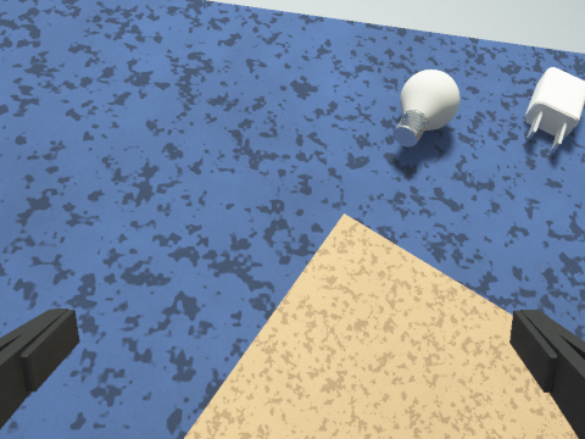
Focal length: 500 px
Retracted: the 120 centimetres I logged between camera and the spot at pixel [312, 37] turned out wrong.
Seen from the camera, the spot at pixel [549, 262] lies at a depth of 21 centimetres.
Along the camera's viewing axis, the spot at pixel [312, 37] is 26.4 centimetres out.
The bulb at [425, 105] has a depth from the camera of 21.8 centimetres.
